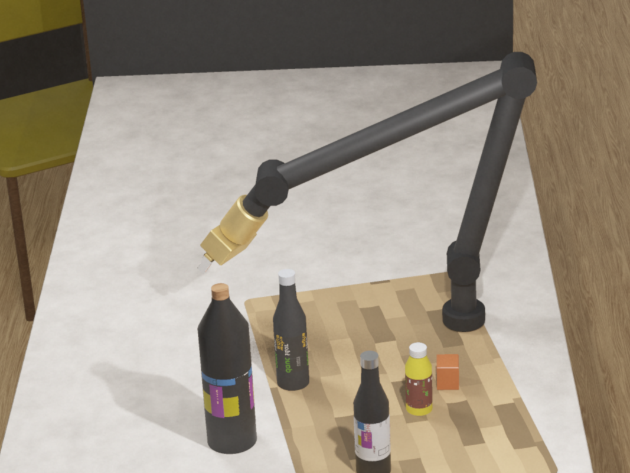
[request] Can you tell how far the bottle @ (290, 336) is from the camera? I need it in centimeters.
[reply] 338
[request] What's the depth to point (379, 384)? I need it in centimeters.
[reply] 312
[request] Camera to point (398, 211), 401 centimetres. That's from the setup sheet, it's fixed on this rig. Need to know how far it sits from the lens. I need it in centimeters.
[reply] 401
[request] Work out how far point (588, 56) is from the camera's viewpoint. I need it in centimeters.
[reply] 635
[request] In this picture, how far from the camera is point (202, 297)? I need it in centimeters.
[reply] 374
